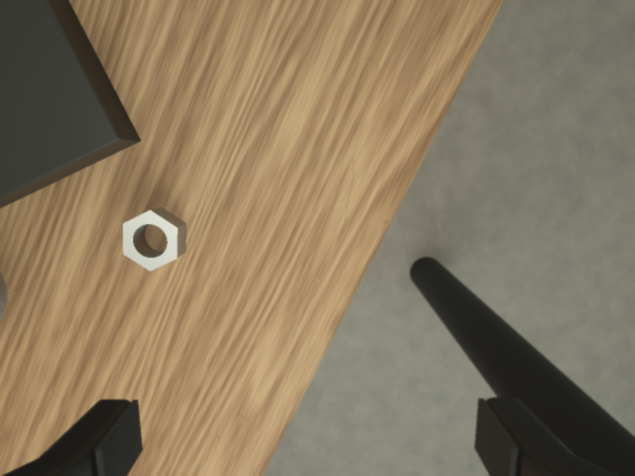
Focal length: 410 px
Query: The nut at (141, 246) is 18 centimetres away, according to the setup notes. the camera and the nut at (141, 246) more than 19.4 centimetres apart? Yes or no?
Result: No.
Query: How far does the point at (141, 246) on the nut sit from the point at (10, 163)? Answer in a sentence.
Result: I get 5.8 centimetres.
